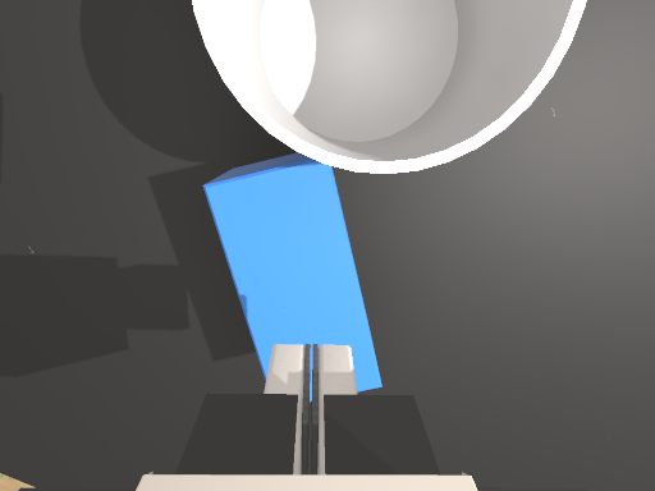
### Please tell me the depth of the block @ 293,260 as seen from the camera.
Approx. 15.3 centimetres.

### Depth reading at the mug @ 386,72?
Approx. 18.1 centimetres.

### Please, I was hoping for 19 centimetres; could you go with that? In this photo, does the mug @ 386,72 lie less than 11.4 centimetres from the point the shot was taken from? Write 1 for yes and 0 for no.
0

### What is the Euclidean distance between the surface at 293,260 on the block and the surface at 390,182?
Approx. 7.1 centimetres.

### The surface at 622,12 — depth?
Approx. 17.9 centimetres.

